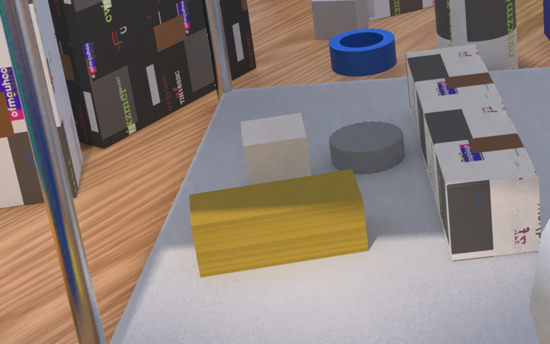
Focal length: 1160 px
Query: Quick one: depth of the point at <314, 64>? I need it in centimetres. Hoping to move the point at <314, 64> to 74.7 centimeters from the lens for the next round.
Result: About 86.1 cm.
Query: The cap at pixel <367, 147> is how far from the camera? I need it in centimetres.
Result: About 64.5 cm.
